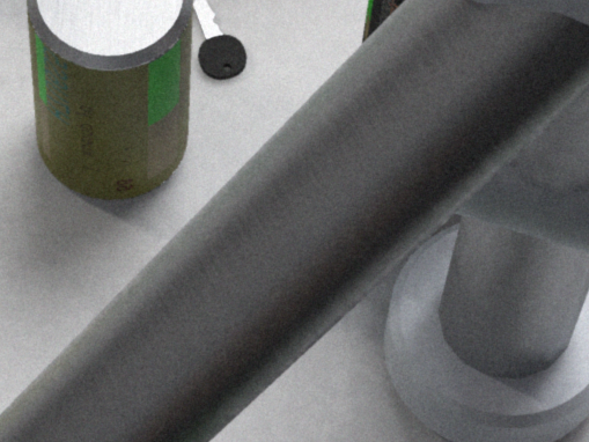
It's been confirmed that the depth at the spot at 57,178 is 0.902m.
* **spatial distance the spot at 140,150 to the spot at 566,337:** 0.155m.
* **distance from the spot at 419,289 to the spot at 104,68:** 0.132m.
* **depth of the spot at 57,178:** 0.902m.
